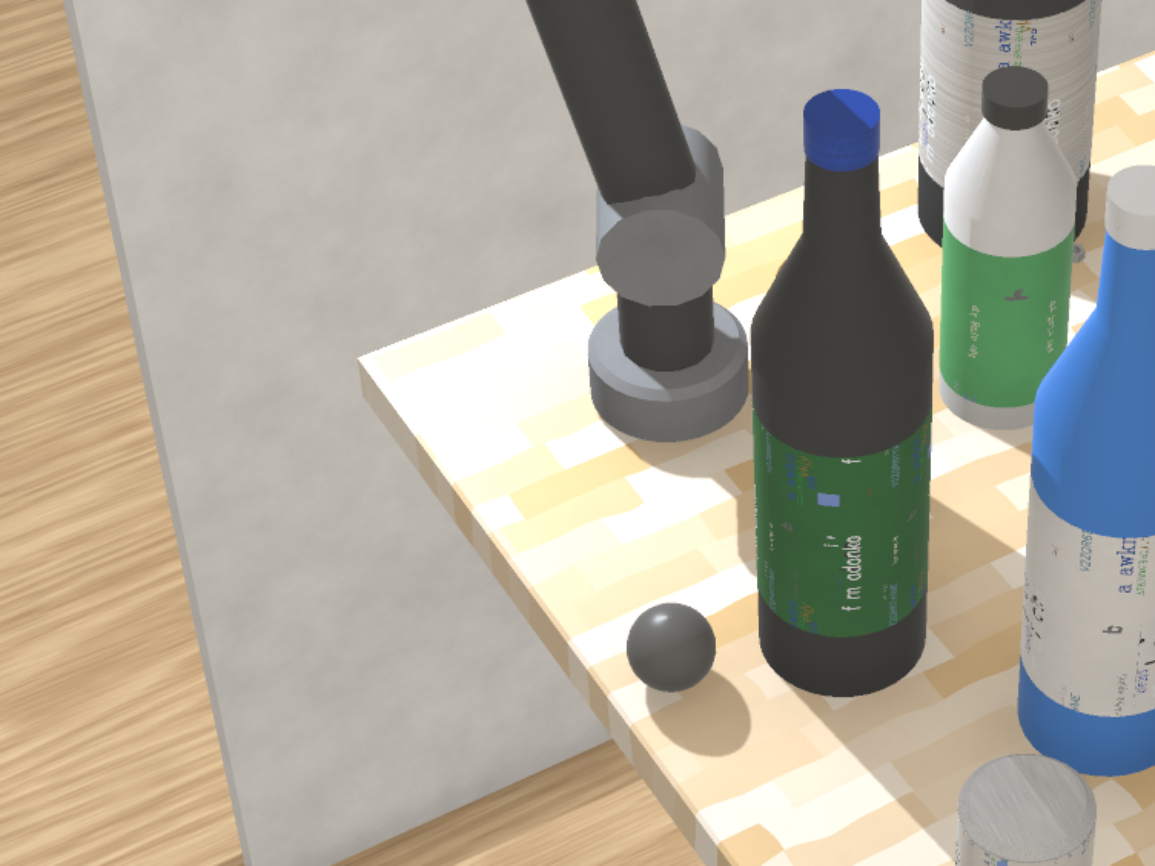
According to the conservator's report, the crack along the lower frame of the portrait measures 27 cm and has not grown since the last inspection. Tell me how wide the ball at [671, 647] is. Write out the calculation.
Depth ≈ 143.4 cm
Opposite edges: (627, 647), (714, 647)
Apparent size = 714 - 627 = 87 px
Focal length ≈ 3260 px
Actual size = depth * apparent size / focal length = 143.4 * 87 / 3260 = 3.8 cm
